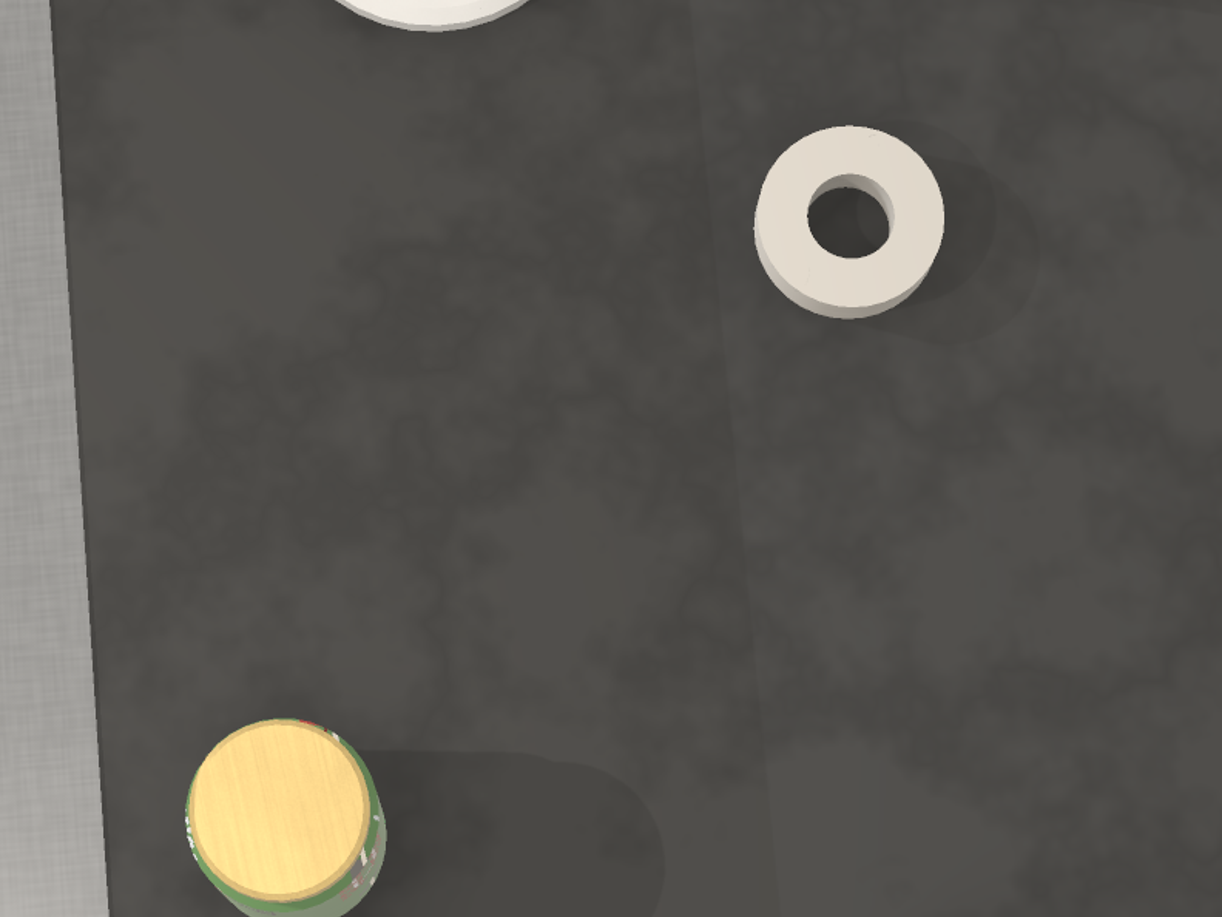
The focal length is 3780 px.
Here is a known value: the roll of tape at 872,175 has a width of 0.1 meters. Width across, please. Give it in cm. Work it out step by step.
Actual span ≈ 10.0 cm (your figure)
No estimate is needed, so the answer is 10.0 cm.
